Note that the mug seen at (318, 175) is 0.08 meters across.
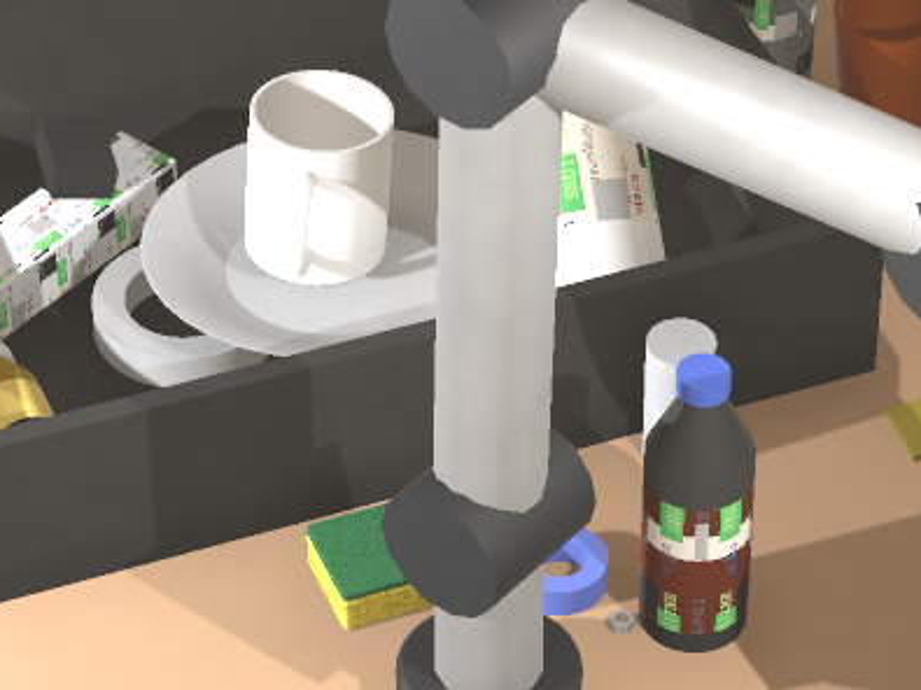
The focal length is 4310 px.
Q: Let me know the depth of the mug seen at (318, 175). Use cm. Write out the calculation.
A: Physical size: about 8.0 cm (given)
Endpoints: (248, 173), (388, 181)
Size in pixels = sqrt((388 - 248)^2 + (181 - 173)^2) = 140 px
Depth = focal length * physical size / size in pixels = 4310 * 8.0 / 140 = 246.3 cm
